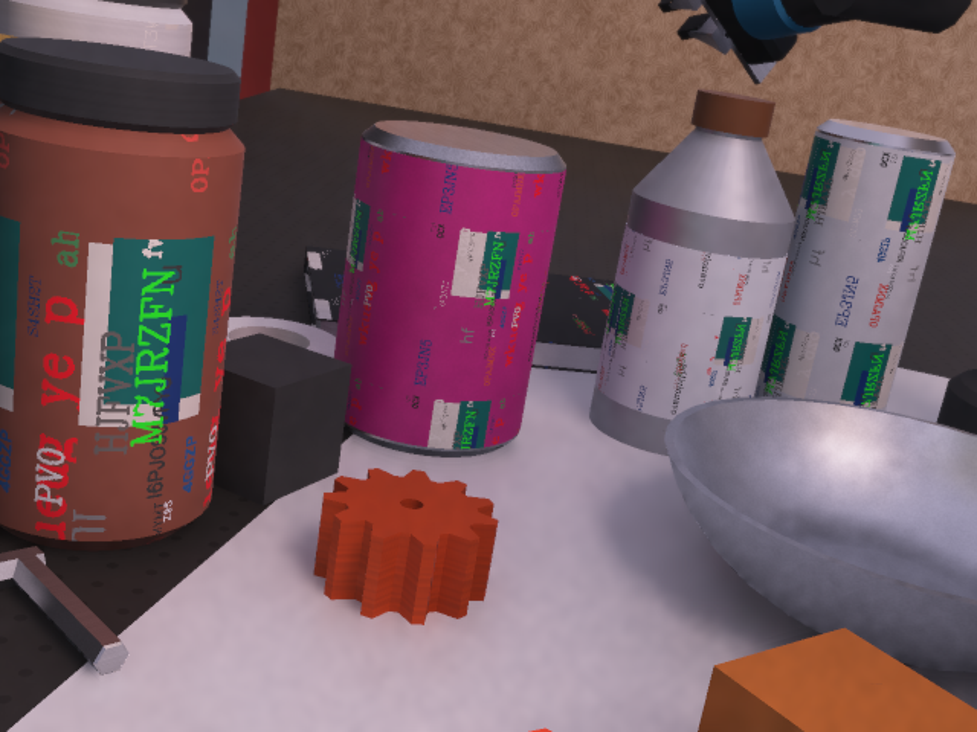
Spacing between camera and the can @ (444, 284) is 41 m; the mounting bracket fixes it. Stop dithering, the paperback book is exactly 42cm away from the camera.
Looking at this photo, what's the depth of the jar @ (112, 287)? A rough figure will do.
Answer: roughly 30cm
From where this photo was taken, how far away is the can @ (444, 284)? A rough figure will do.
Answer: I think there's been a mix-up: it looks like 41cm, not 41 m.
